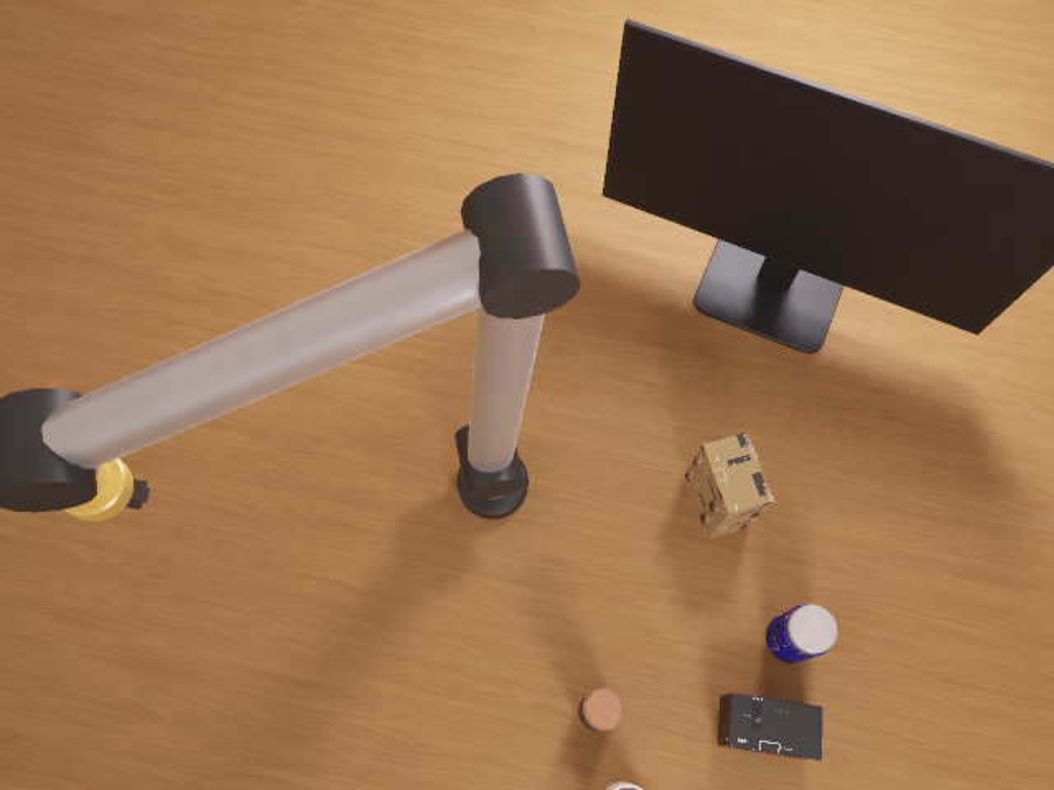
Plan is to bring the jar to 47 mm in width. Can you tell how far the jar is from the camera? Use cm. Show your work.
Actual size ~ 6.5 cm
Endpoints: (789, 610), (813, 657)
Size in pixels = sqrt((813 - 789)**2 + (657 - 610)**2) = 53 px
Focal length ~ 910 px
Distance = focal length * actual size / size in pixels = 910 * 6.5 / 53 = 111.6 cm
